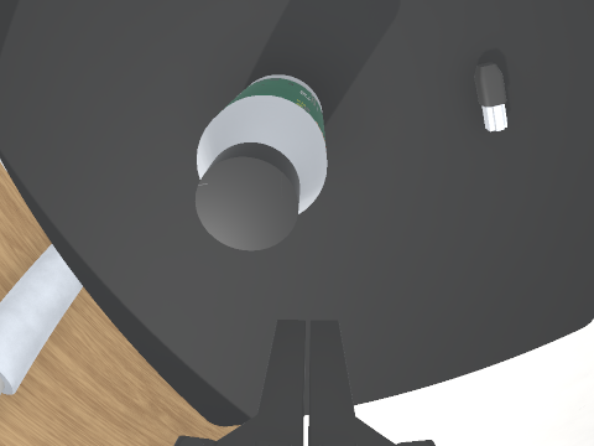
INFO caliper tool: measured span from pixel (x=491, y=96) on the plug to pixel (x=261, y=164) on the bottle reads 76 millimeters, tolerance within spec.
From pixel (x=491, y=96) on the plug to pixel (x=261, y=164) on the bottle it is 76 millimeters.
